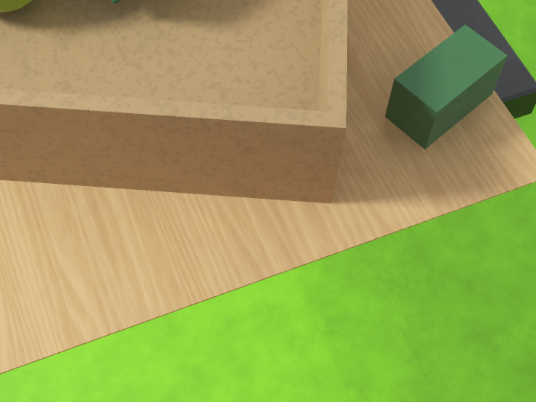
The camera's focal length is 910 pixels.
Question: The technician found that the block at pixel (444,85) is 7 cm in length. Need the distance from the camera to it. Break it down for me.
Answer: Physical size ≈ 7.0 cm (your figure)
Opposite edges: (395, 125), (493, 45)
Size in the image = √((493 − 395)² + (125 − 45)²) = 127 px
Depth = focal length × physical size ÷ size in the image = 910 × 7.0 ÷ 127 = 50.2 cm
